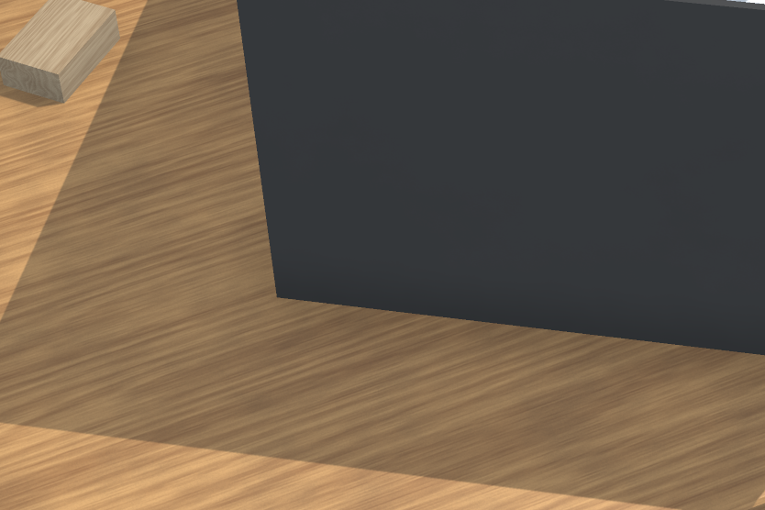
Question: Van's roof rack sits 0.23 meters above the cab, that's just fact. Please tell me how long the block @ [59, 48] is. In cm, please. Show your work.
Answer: Depth ~ 132.4 cm
Edges: (21, 90), (96, 4)
Apparent span = sqrt((96 - 21)**2 + (90 - 4)**2) = 114 px
Focal length ~ 2360 px
Actual span = depth * apparent span / focal length = 132.4 * 114 / 2360 = 6.4 cm
